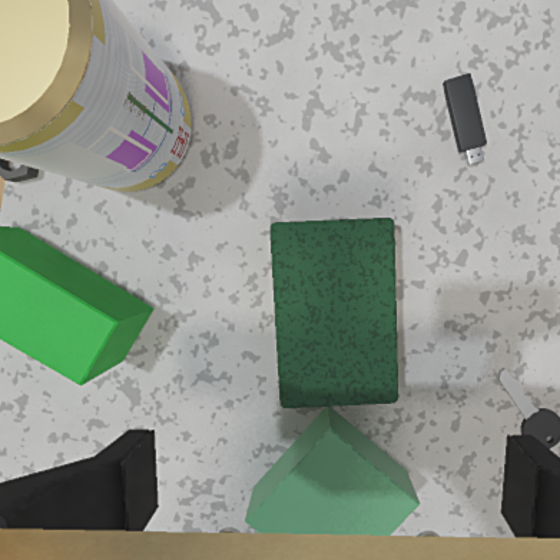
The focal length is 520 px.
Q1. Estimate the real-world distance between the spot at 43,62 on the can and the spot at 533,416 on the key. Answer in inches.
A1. About 10.2 inches.

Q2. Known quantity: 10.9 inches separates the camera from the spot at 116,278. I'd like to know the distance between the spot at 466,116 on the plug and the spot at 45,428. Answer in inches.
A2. I get 10.6 inches.

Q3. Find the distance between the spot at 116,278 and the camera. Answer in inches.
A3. That's 10.9 inches.

